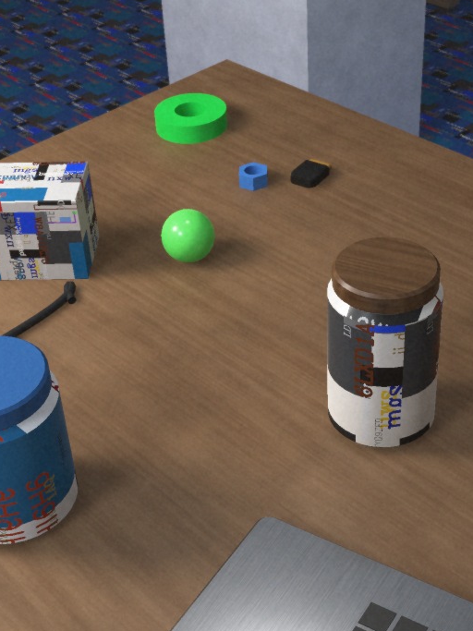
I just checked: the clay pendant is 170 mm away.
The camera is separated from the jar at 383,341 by 690 mm.
